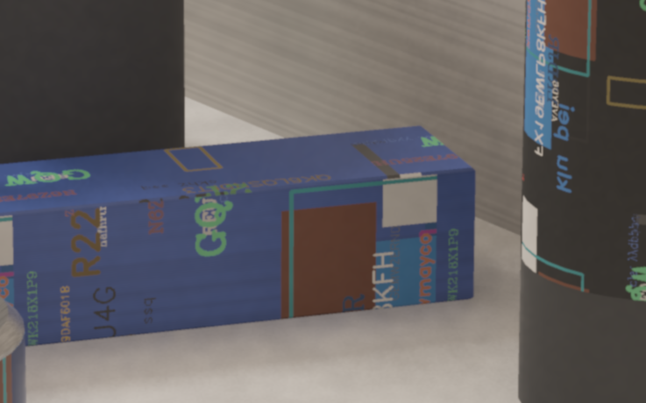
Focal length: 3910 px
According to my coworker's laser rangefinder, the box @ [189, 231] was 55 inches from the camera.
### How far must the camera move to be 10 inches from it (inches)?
45 inches

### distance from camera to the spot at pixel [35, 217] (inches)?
54.2 inches

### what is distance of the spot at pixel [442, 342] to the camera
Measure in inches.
55 inches

